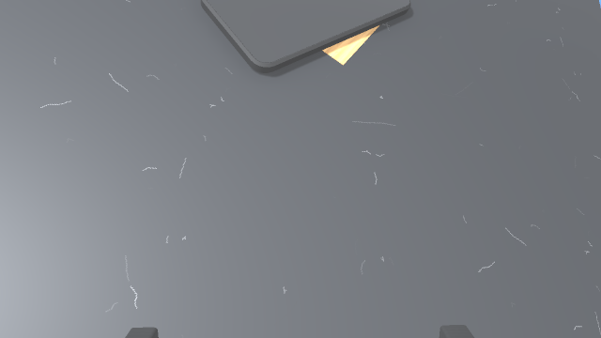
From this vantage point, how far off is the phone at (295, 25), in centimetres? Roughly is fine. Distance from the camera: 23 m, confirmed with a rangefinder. That 23 m doesn't fit this picture. I'd estimate 23cm.
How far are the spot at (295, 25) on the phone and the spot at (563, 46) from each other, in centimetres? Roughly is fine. 24cm or so.
